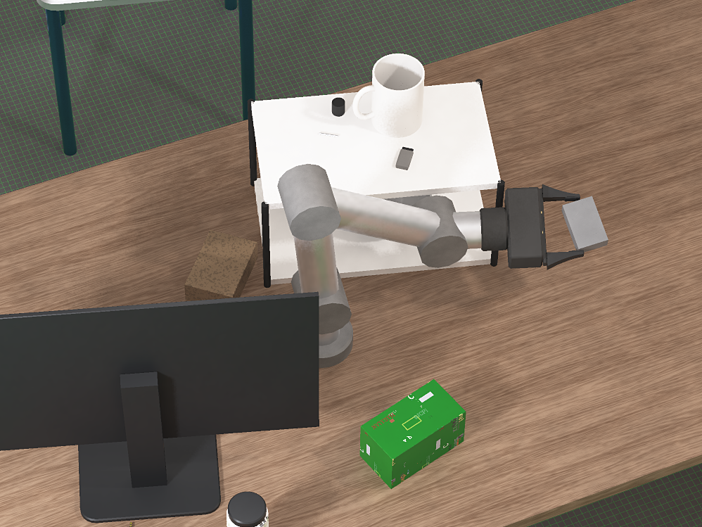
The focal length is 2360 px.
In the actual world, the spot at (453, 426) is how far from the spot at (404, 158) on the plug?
That's roughly 0.46 metres.
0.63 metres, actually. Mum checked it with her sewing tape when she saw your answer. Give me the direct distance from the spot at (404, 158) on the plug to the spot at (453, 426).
Straight line: 0.63 metres.
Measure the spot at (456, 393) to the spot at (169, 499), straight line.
It comes to 0.7 metres.
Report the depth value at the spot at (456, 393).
5.3 metres.
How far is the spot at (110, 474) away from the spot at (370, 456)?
0.57 metres
